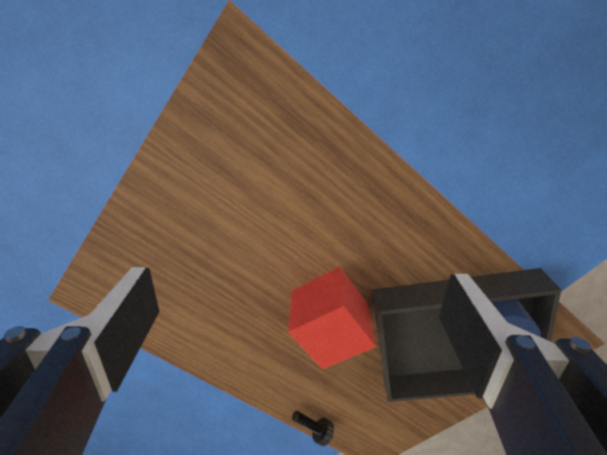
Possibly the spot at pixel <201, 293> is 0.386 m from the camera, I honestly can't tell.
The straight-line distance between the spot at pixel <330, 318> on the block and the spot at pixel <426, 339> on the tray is 0.135 m.
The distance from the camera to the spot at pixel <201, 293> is 0.337 m.
